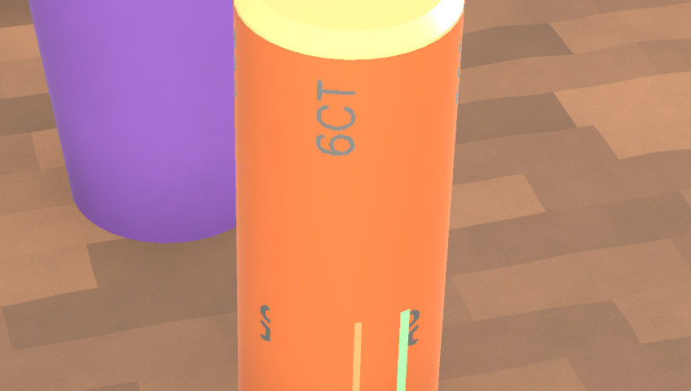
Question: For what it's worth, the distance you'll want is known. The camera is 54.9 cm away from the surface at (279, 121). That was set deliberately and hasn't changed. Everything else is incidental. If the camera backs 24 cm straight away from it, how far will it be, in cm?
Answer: 78.9 cm.

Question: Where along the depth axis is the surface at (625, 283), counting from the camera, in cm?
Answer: 70.9 cm.

